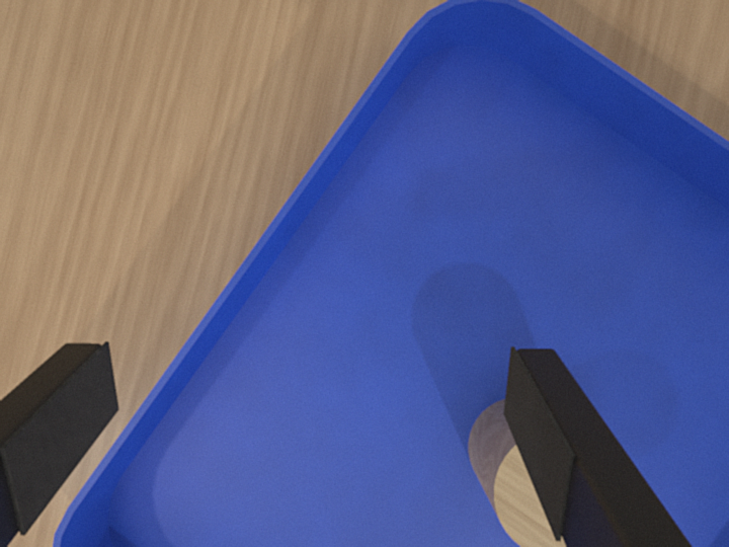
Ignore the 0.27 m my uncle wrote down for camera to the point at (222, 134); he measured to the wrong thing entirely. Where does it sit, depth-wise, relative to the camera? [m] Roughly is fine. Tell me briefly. The depth of the point at (222, 134) is 0.22 m.
